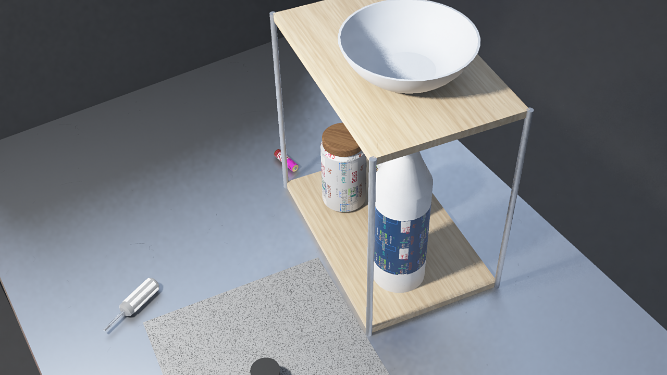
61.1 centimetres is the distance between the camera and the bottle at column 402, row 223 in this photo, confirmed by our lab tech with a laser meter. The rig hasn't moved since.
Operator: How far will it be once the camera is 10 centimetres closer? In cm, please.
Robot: 51.1 centimetres
